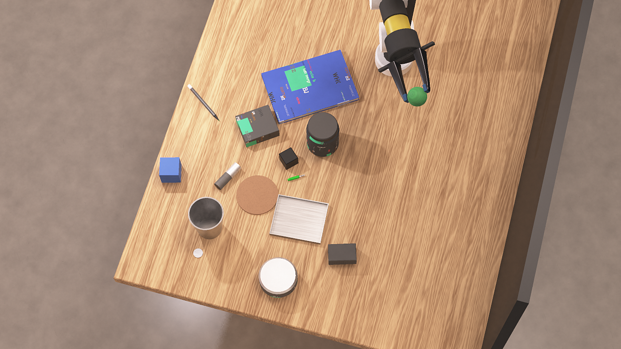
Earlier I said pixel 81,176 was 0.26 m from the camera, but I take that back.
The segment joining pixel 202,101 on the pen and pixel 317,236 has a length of 0.43 m.
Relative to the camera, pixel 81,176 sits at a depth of 3.29 m.
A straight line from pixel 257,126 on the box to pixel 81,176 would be 0.85 m long.
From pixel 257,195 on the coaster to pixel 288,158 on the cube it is 0.11 m.
